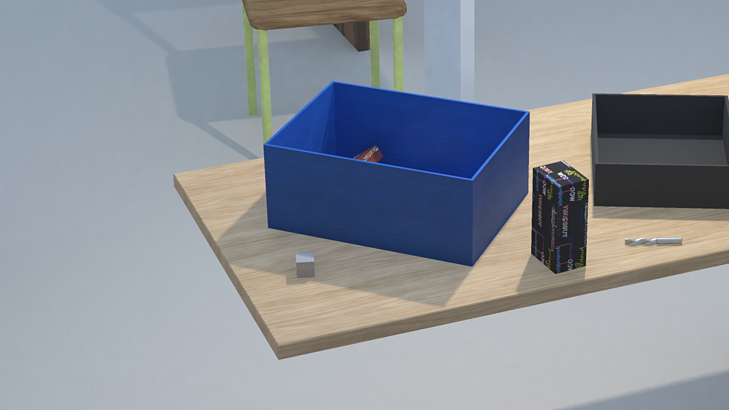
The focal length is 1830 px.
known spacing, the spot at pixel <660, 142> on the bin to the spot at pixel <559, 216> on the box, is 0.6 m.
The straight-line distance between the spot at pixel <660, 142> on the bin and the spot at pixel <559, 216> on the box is 0.6 m.
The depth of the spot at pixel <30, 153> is 5.6 m.
